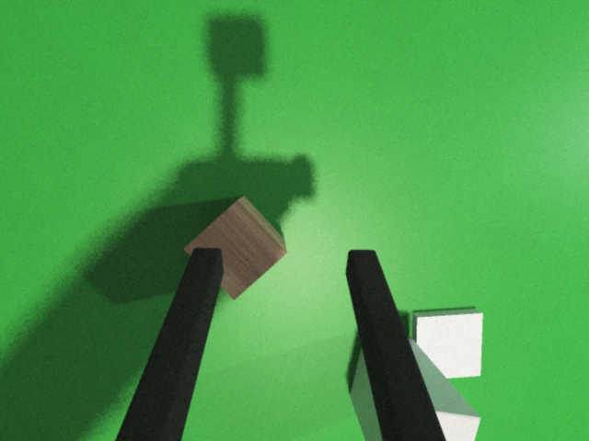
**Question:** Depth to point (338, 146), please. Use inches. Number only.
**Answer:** 10

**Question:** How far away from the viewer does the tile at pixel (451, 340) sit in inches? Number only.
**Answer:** 11

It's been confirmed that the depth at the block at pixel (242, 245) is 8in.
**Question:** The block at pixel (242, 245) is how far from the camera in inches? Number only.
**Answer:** 8

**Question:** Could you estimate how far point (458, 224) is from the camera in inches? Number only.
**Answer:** 10

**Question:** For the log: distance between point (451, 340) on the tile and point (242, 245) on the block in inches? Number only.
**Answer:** 7

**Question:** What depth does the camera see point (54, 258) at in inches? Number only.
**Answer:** 9

